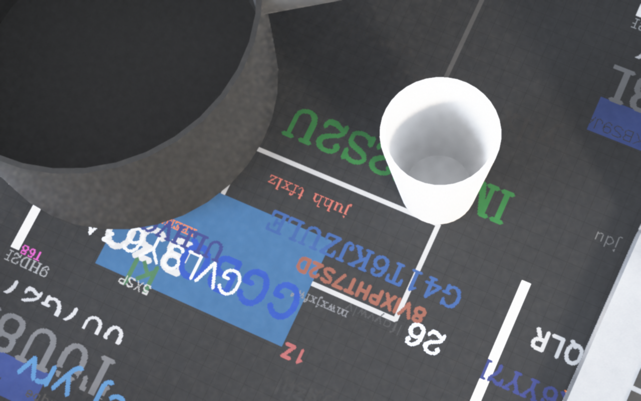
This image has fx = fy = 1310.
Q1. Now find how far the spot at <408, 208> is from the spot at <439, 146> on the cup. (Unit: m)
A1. 0.042

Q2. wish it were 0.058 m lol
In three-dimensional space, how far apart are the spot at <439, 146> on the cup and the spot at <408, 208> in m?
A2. 0.042

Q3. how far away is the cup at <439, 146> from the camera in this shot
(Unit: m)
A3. 0.789

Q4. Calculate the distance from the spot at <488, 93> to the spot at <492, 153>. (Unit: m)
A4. 0.12

